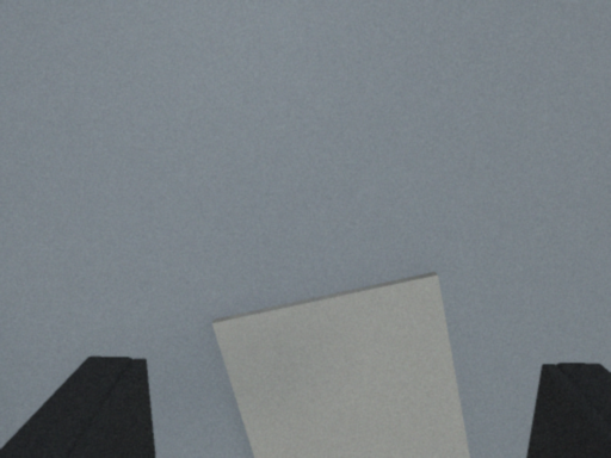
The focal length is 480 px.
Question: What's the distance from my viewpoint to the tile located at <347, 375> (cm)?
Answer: 13 cm.

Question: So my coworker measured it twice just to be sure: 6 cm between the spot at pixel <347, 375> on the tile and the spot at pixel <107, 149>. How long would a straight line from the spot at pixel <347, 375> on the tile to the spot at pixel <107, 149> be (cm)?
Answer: 6 cm.

